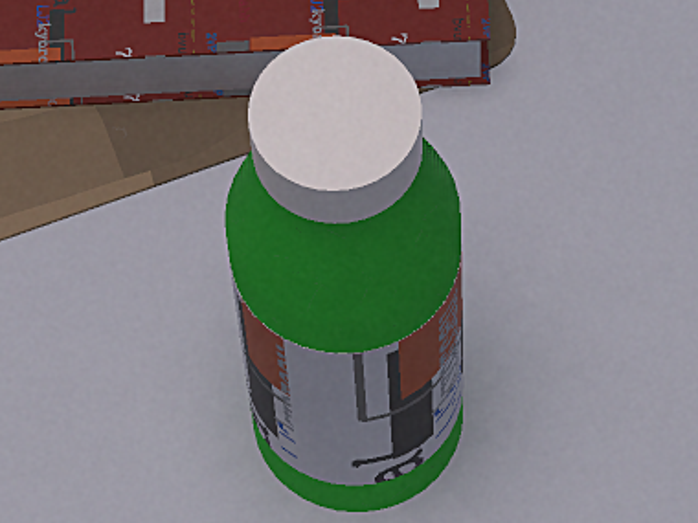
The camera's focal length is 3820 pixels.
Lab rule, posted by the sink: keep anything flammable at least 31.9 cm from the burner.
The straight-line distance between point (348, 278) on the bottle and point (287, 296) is 1.3 cm.
